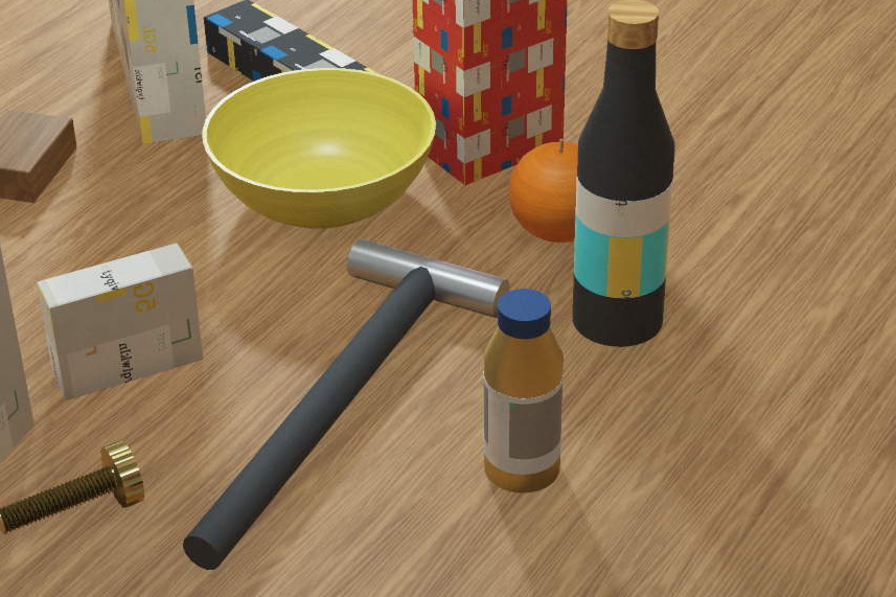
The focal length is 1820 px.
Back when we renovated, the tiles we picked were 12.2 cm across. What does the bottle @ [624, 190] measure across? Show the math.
Depth ≈ 112.7 cm
Endpoints: (578, 170), (672, 176)
Apparent size = √((672 − 578)² + (176 − 170)²) = 94 px
Real size = depth × apparent size / focal length = 112.7 × 94 / 1820 = 5.8 cm
